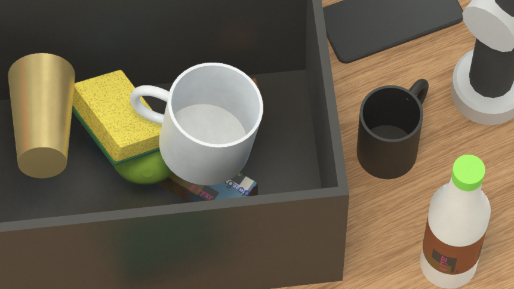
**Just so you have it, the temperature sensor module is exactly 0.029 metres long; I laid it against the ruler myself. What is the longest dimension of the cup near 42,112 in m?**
0.12

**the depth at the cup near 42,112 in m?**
1.63

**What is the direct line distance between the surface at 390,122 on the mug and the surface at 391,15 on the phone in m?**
0.14

